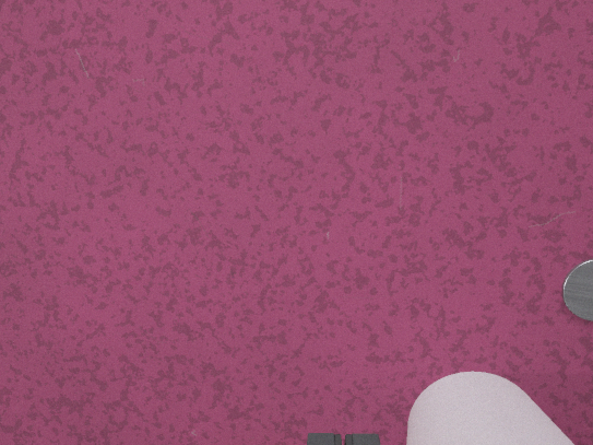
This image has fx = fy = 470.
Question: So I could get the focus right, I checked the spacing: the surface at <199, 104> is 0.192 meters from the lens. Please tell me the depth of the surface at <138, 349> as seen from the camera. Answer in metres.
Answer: 0.218 meters

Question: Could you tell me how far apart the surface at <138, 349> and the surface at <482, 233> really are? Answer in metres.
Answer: 0.161 meters

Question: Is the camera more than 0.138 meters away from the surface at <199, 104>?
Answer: Yes

